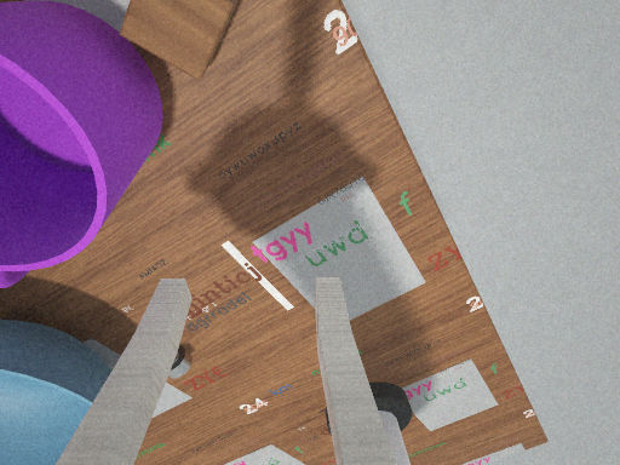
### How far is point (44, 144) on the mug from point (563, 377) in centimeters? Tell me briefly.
~270.3 centimetres

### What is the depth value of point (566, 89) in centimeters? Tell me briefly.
Roughly 110.5 centimetres from the viewpoint.

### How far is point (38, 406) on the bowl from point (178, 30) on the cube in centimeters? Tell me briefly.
It comes to 33.5 centimetres.

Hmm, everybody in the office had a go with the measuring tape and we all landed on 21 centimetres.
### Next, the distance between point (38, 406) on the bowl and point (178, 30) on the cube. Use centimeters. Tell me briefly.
Straight line: 21 centimetres.

